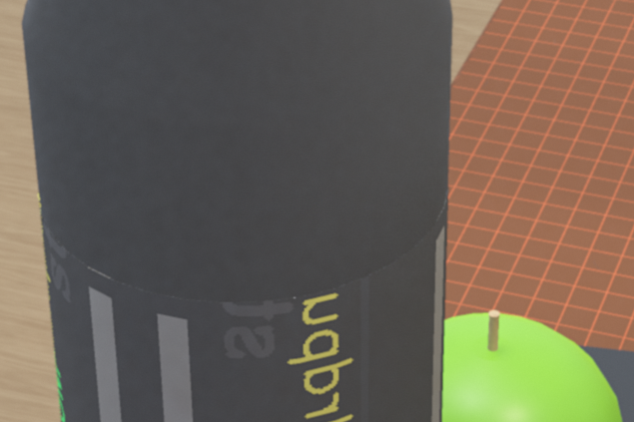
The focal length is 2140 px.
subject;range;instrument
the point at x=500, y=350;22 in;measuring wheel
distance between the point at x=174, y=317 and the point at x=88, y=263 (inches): 0.8
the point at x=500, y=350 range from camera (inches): 22
